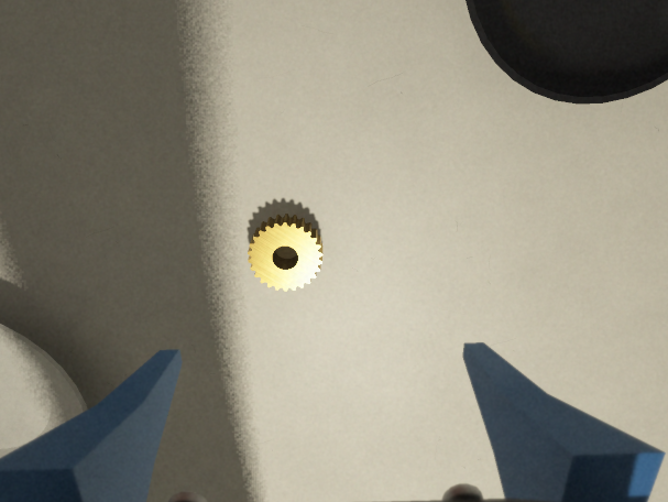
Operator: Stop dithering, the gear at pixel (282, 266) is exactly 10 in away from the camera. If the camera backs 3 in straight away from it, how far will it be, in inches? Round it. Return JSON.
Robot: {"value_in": 13}
